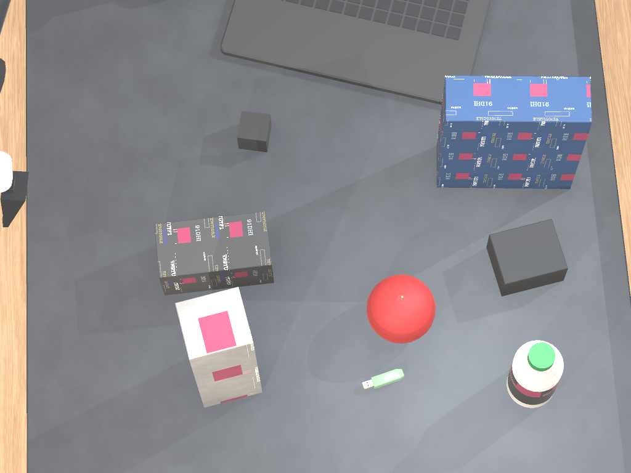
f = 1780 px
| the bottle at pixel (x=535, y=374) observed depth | 6.5 ft. |
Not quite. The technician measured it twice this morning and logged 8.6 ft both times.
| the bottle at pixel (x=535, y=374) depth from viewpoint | 8.6 ft. |
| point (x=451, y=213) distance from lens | 9.4 ft. |
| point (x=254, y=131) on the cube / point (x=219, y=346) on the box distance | 1.6 ft. |
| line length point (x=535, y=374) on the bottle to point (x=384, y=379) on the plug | 0.8 ft. |
